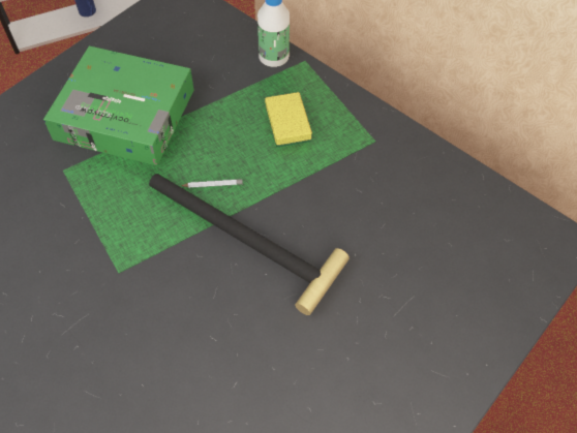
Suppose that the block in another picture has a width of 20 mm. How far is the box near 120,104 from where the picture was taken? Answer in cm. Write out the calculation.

Actual size ≈ 20.3 cm
Endpoints: (62, 90), (179, 118)
Size in the image = sqrt((179 - 62)^2 + (118 - 90)^2) = 120 px
Focal length ≈ 670 px
Distance = focal length * actual size / size in the image = 670 * 20.3 / 120 = 113.3 cm
